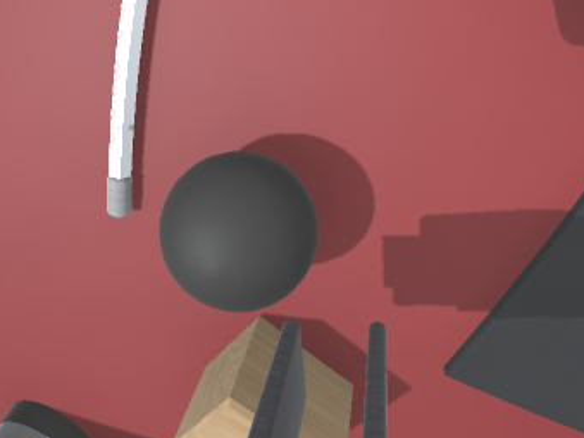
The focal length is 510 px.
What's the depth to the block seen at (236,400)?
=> Roughly 5 inches.
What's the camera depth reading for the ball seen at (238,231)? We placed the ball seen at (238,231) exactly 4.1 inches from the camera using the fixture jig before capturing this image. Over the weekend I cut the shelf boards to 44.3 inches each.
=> 4.1 inches.
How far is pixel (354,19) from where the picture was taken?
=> Roughly 4.6 inches.
